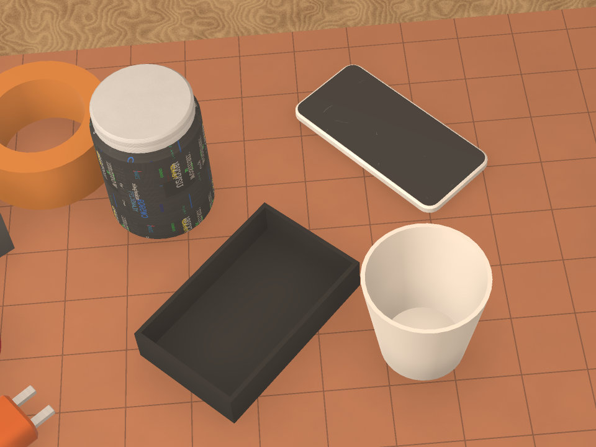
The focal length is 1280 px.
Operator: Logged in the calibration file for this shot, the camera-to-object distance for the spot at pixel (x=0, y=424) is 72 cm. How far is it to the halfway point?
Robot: That would be 36 cm.
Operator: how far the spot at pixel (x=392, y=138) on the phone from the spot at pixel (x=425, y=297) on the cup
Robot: In the real scene, the spot at pixel (x=392, y=138) on the phone and the spot at pixel (x=425, y=297) on the cup are separated by 12.9 cm, point to point.
